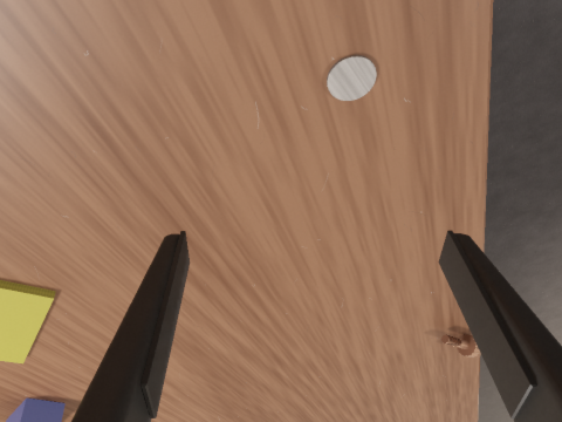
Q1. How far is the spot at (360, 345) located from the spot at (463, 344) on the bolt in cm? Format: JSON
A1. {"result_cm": 8.8}

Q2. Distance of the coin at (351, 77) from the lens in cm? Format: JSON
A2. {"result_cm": 19.2}

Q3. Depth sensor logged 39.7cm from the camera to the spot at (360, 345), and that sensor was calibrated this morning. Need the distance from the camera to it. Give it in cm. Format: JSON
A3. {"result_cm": 39.7}

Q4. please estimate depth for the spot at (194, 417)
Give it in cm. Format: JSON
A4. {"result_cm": 49.2}

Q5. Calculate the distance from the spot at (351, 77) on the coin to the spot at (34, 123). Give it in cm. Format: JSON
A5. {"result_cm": 14.1}

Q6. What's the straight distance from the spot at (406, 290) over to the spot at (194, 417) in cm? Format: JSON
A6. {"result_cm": 30.2}

